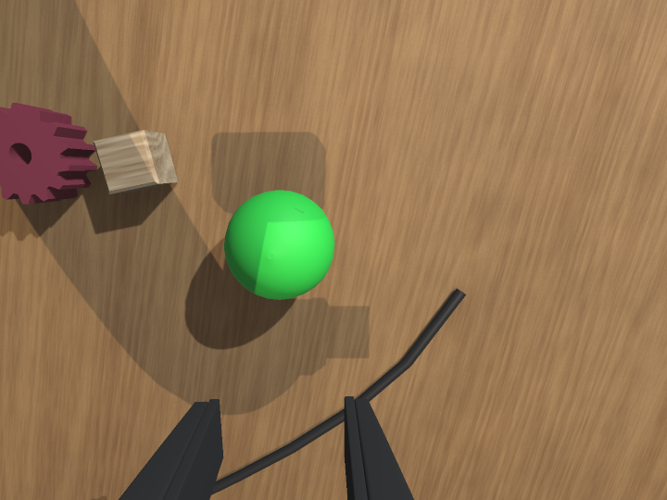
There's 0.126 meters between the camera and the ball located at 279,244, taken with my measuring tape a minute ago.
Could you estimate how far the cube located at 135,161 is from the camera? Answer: The depth is 0.142 meters.
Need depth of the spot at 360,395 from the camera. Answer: 0.174 meters.
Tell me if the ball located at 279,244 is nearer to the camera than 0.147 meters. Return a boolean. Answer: True
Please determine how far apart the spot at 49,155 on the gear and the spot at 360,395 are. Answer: 0.15 meters
